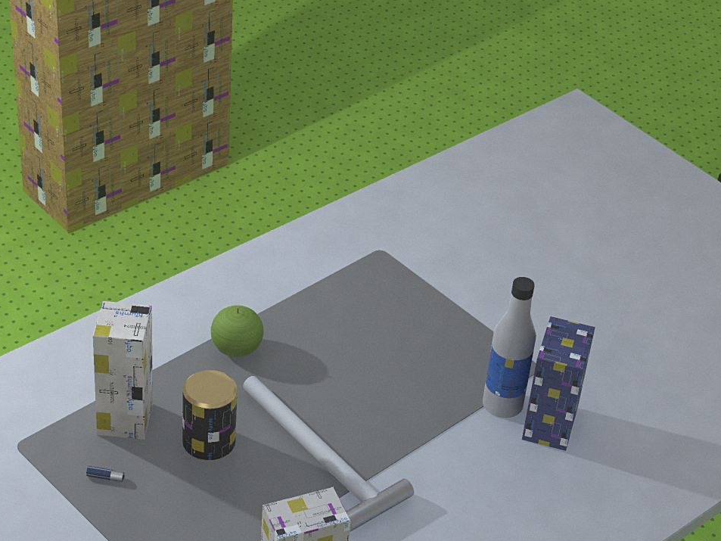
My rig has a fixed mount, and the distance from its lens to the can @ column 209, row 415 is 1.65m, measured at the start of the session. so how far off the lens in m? 1.65m
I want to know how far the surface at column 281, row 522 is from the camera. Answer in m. 1.48m
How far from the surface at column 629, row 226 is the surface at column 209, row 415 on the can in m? 0.63m
